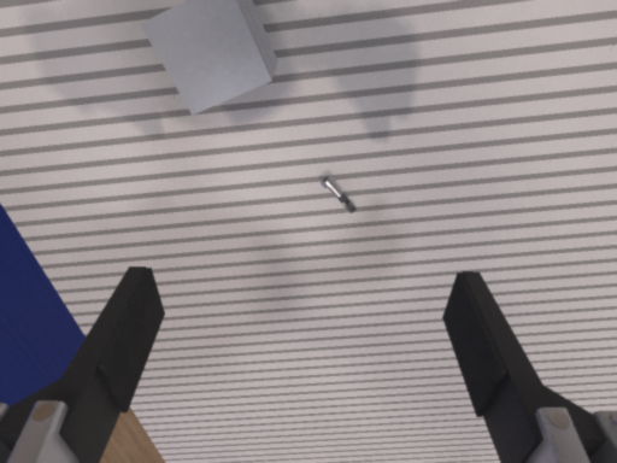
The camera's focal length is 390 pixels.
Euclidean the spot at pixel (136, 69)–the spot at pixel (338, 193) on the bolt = 11.9 centimeters.
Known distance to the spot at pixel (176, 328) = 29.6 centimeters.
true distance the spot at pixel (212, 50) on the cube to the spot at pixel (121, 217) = 13.2 centimeters.
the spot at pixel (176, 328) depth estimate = 29.6 centimeters.
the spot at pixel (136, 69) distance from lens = 19.2 centimeters.
